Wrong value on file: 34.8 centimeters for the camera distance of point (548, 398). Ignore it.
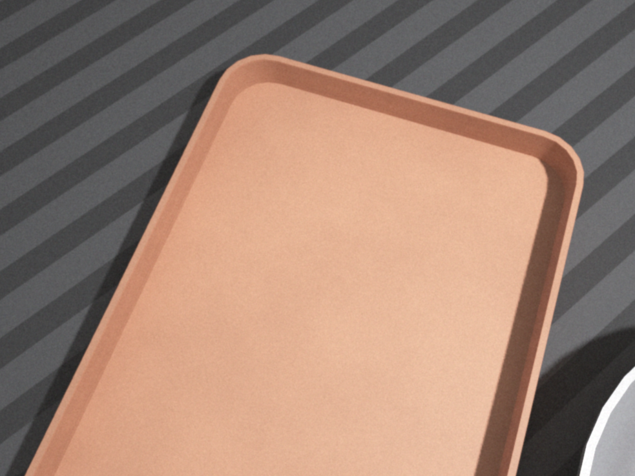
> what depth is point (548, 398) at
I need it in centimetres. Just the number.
30.5
